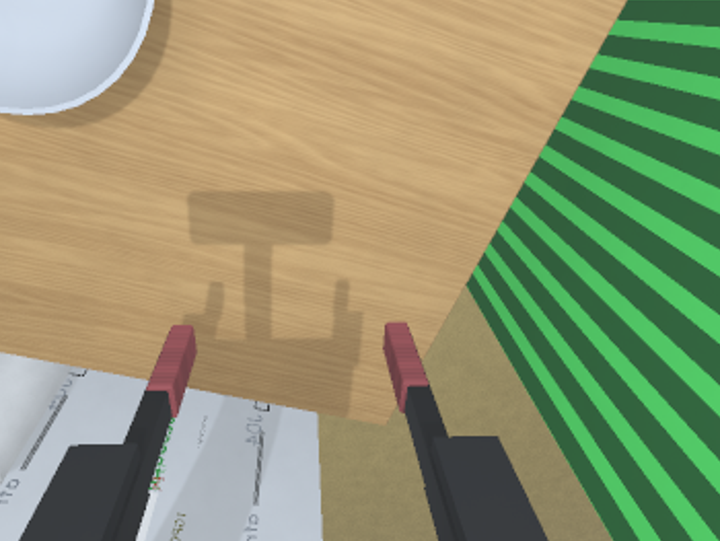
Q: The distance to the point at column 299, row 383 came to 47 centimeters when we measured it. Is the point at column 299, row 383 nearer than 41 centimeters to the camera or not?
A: no
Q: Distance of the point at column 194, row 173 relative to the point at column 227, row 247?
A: approximately 7 centimeters
